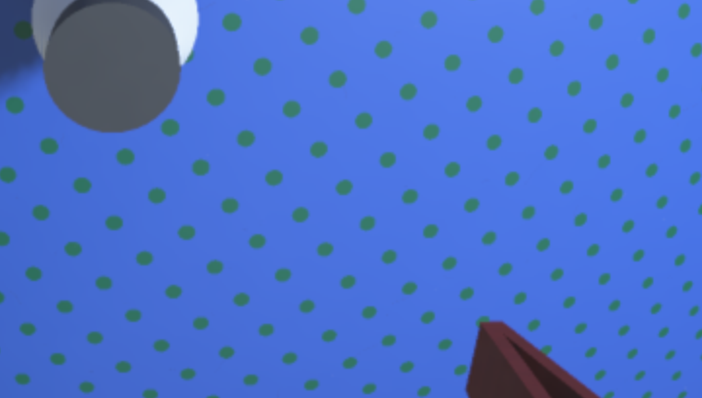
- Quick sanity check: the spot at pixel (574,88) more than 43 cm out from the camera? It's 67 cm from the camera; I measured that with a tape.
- yes
